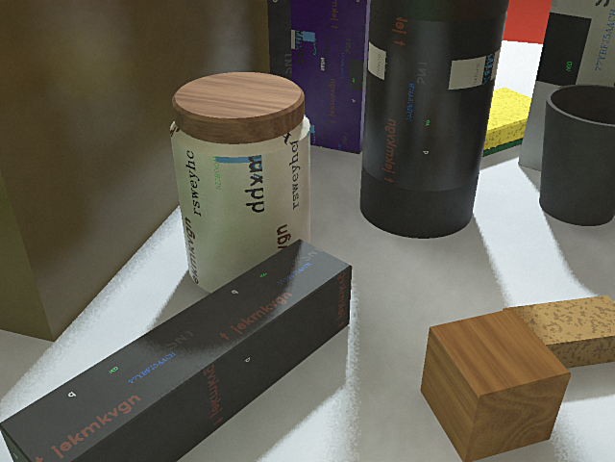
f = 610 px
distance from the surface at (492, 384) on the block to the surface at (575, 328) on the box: 9.6 centimetres
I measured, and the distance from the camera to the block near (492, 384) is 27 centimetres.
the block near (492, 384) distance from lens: 27 centimetres
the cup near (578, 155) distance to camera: 42.8 centimetres
